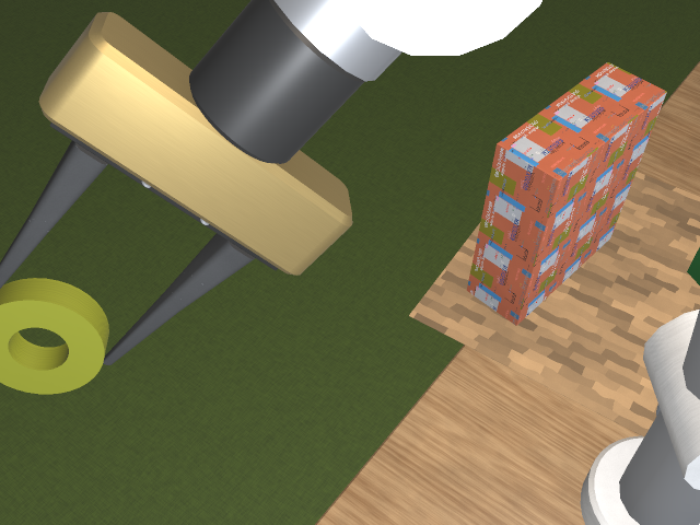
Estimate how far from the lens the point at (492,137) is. ~202.9 cm
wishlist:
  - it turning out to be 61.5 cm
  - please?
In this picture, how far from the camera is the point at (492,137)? ~202.9 cm
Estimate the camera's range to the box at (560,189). ~67.7 cm
